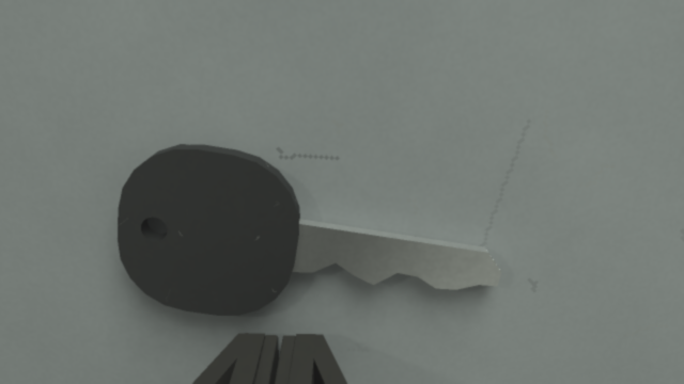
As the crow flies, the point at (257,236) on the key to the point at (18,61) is 4.2 centimeters.
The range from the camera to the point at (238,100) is 7.6 centimeters.
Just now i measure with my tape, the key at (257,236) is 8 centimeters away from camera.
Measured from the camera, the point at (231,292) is 8.3 centimeters away.
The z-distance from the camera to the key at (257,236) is 8 centimeters.
